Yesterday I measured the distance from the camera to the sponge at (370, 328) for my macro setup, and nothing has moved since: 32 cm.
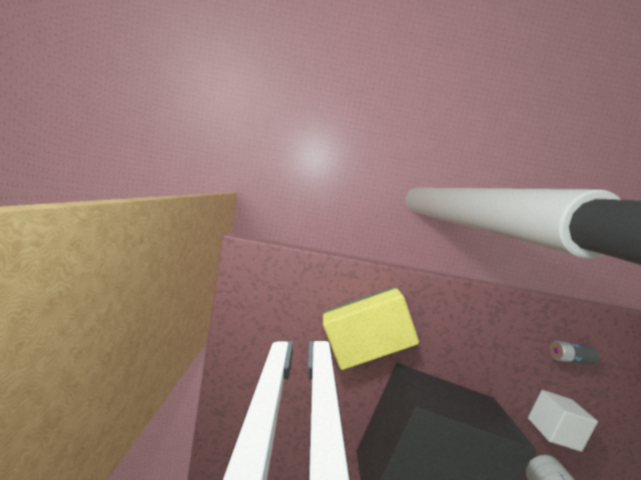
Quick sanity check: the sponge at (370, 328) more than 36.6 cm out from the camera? no
